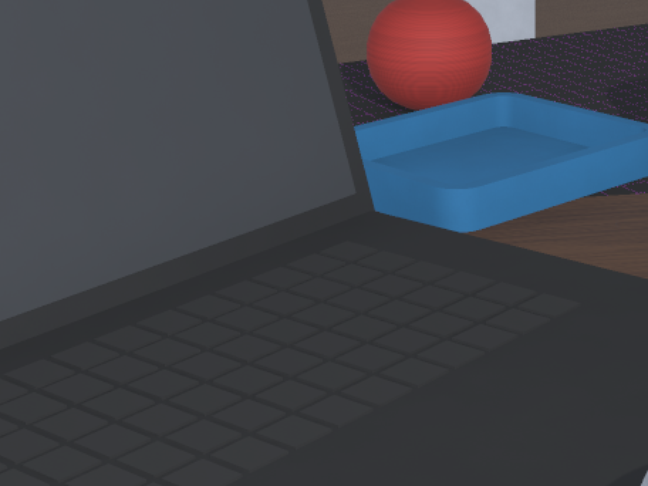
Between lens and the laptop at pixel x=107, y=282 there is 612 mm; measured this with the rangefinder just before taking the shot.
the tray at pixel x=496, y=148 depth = 830 mm
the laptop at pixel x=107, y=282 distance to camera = 612 mm
